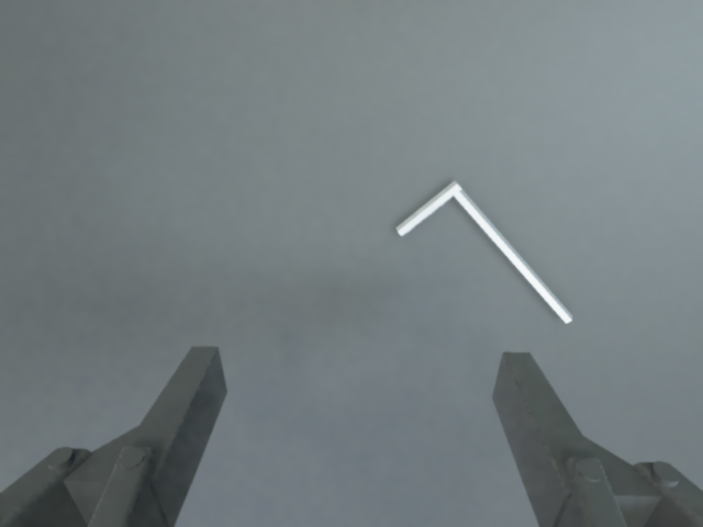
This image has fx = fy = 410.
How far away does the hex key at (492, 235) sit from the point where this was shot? about 0.158 metres
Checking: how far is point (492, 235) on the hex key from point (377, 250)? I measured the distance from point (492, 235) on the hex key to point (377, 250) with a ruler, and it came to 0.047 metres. 0.047 metres
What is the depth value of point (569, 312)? about 0.174 metres
